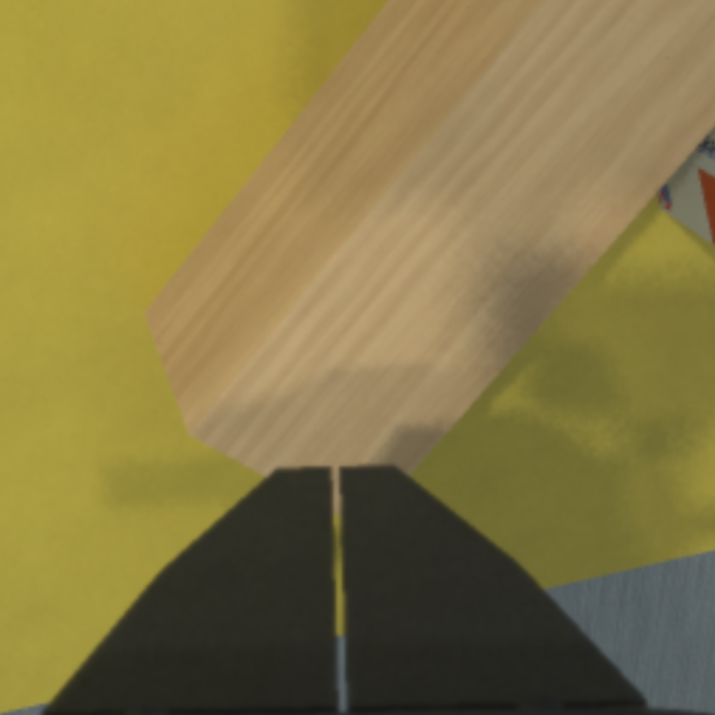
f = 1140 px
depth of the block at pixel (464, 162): 233 millimeters.
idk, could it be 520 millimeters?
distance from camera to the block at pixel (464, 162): 233 millimeters.
